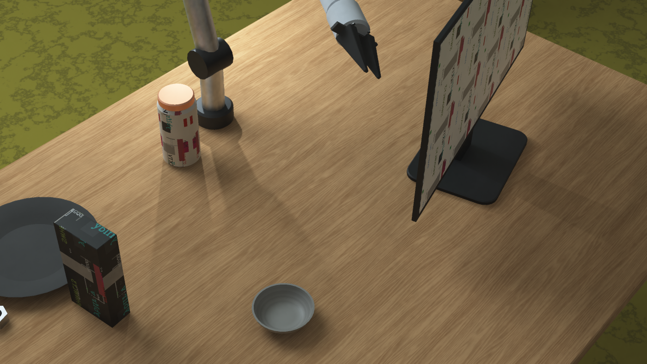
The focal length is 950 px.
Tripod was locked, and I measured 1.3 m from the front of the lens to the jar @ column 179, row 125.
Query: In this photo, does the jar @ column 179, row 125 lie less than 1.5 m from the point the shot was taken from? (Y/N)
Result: Y
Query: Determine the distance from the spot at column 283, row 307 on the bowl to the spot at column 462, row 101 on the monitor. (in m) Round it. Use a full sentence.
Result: The Euclidean distance from the spot at column 283, row 307 on the bowl to the spot at column 462, row 101 on the monitor measures 0.3 m.
